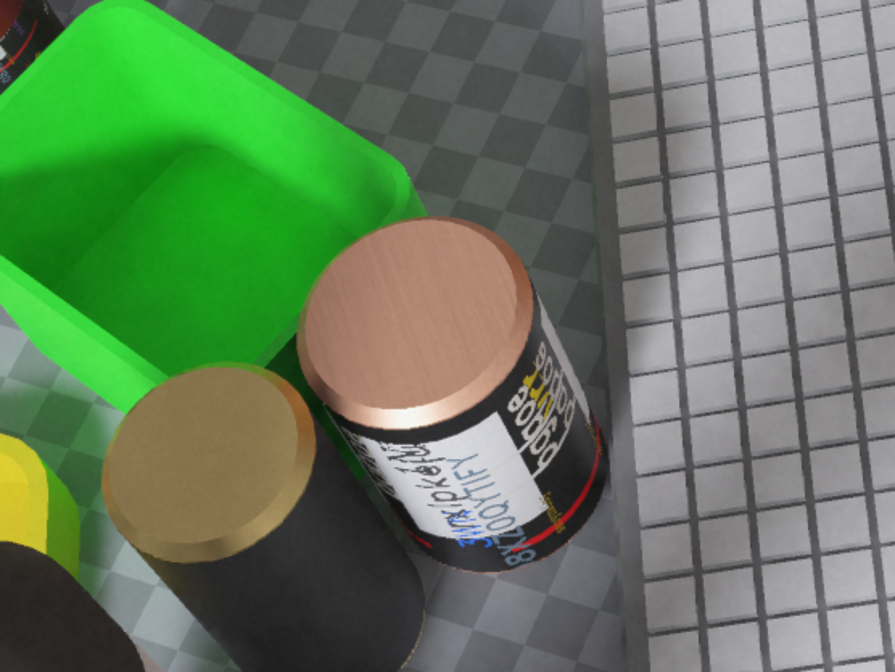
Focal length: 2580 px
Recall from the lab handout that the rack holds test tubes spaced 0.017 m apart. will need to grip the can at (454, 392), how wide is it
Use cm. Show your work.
Depth ≈ 78.8 cm
Edge pixels: (351, 448), (560, 343)
Apparent size = √((560 − 351)² + (448 − 343)²) = 234 px
True size = depth × apparent size ÷ focal length = 78.8 × 234 ÷ 2580 = 7.1 cm
